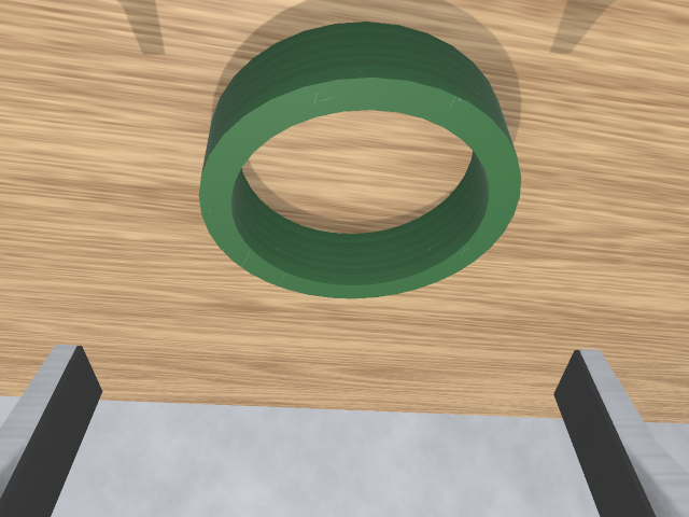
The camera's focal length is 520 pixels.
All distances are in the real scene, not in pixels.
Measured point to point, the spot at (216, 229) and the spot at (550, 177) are 11.4 cm apart.
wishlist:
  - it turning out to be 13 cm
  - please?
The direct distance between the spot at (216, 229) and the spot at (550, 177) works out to 11.4 cm.
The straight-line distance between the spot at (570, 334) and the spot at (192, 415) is 37.1 cm.
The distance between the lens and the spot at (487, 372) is 30.8 cm.
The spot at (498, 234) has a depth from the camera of 16.5 cm.
